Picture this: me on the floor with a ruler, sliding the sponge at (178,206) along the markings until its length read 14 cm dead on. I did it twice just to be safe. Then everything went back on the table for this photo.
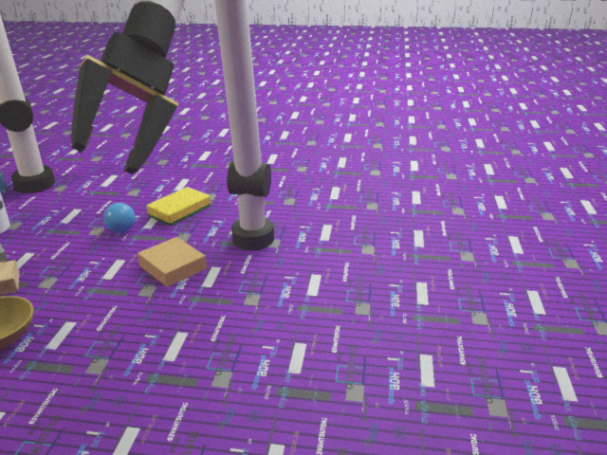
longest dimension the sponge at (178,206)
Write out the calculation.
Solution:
Physical size ≈ 14.0 cm (given)
No estimate is needed, so the answer is 14.0 cm.
